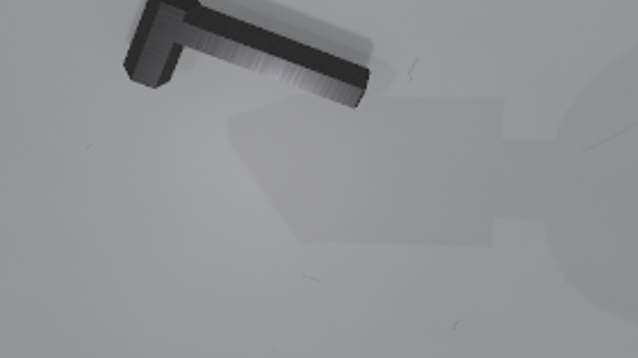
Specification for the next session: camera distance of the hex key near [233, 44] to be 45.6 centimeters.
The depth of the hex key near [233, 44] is 18.3 centimeters.
